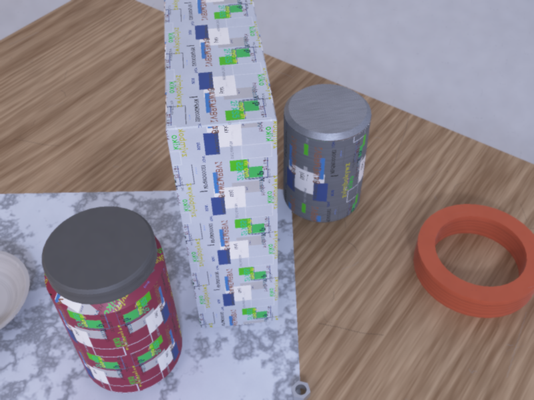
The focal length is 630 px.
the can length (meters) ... 0.126
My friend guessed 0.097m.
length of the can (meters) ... 0.126
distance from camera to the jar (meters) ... 0.385
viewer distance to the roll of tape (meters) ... 0.505
